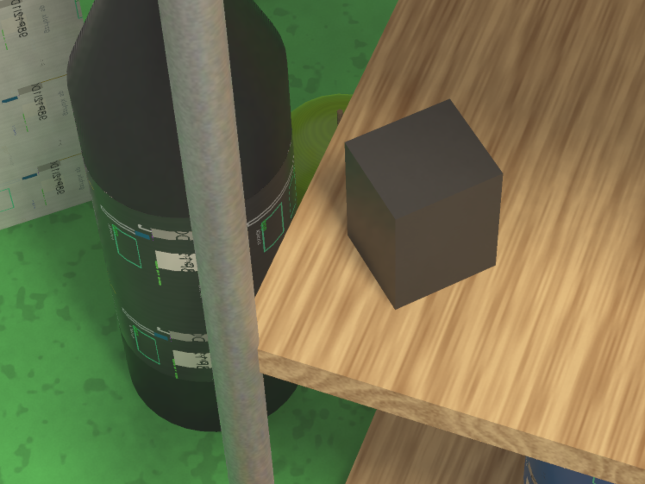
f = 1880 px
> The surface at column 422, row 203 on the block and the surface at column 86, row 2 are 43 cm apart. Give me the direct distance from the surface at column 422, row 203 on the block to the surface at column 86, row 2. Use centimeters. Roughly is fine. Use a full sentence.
Taking depth into account, the surface at column 422, row 203 on the block and the surface at column 86, row 2 are 43 cm apart.
